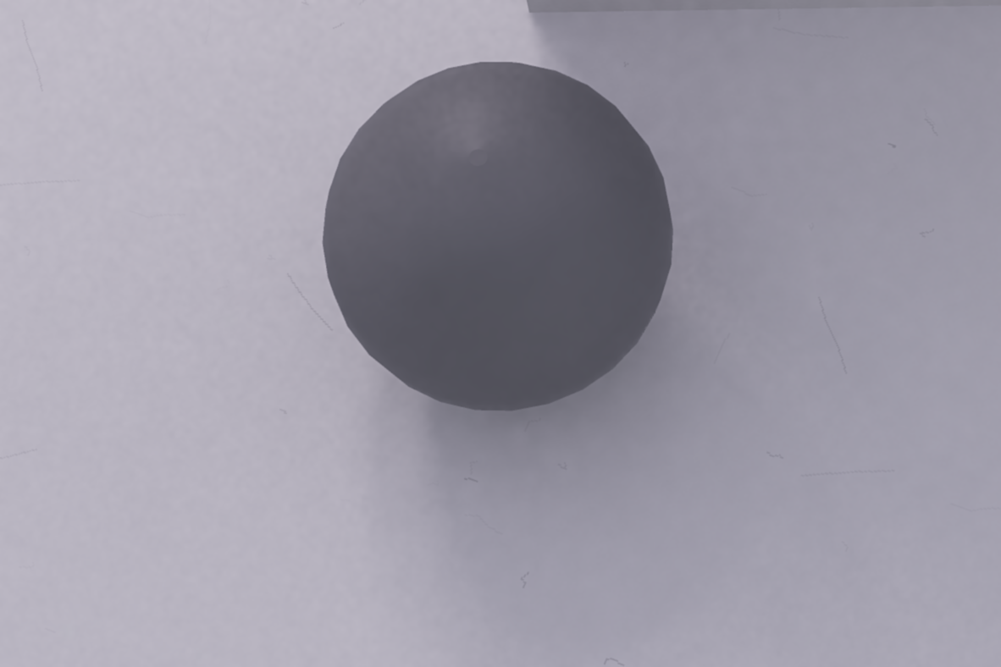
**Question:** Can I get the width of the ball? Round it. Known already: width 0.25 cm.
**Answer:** 0.25 cm can't be right. It looks like about 6 cm.

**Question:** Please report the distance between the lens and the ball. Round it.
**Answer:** It's about 69 cm away.

